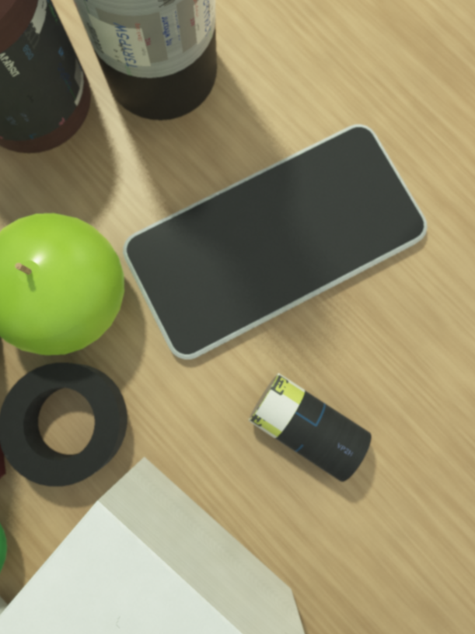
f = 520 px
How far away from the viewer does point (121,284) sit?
0.232 m

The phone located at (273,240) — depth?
0.258 m

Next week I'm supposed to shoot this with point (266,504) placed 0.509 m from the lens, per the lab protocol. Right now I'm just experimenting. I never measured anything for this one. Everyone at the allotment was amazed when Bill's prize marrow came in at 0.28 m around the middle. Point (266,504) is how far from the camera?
0.252 m

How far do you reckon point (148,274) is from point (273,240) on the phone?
0.064 m

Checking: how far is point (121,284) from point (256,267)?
0.067 m

